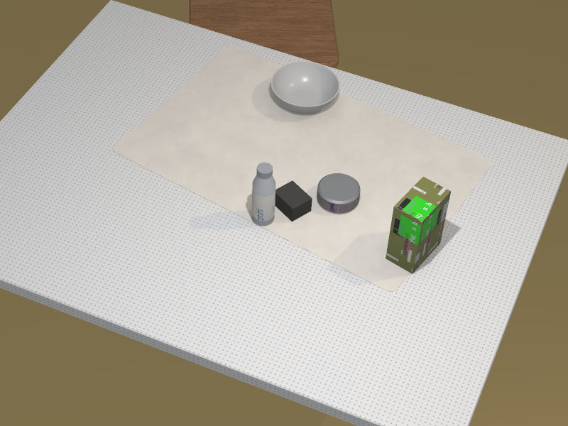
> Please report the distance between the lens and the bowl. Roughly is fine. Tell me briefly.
About 2.5 m.
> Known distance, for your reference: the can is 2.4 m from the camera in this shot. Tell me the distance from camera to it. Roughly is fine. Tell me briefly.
2.4 m, as you mentioned.
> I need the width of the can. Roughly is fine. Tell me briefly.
0.1 m wide.
